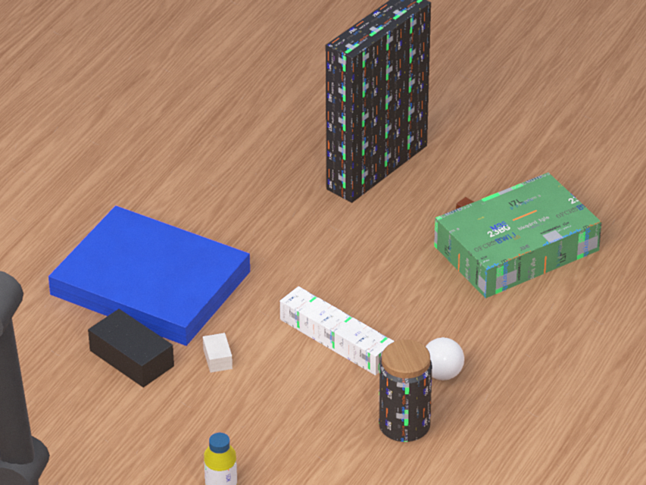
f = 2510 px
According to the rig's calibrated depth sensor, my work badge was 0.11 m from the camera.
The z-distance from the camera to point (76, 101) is 4.38 m.
